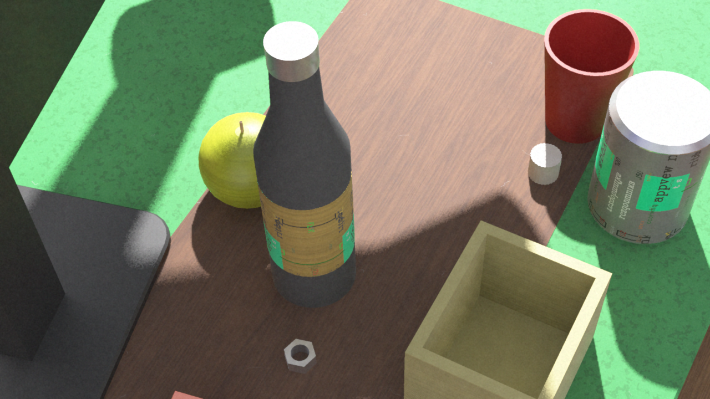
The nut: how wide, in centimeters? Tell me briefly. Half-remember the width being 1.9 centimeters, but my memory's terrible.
Looks like 2 centimeters.
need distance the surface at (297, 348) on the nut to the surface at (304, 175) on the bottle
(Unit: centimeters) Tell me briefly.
Looks like 14.6 centimeters.
